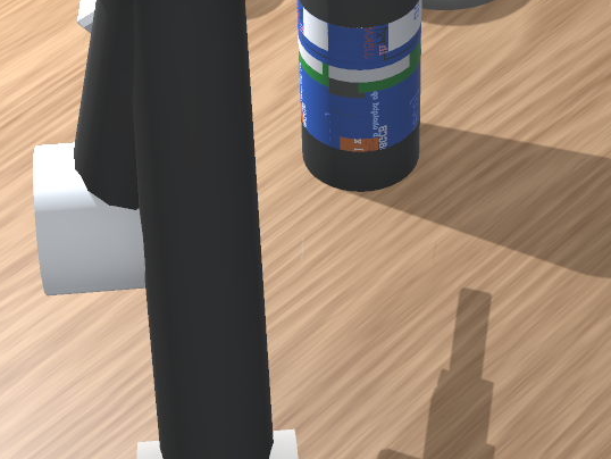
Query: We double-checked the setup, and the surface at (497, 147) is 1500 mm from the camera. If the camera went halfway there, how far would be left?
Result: That comes to 750 mm.
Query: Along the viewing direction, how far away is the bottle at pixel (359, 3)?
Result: 1357 mm from the camera.
